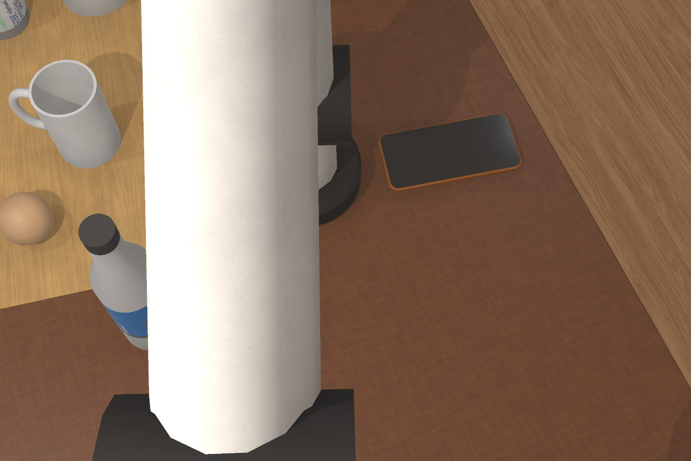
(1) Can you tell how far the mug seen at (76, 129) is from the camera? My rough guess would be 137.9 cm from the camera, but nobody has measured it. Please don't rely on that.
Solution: 98.6 cm.
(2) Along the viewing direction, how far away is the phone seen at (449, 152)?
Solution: 105.4 cm.
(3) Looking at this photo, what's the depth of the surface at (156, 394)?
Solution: 38.3 cm.
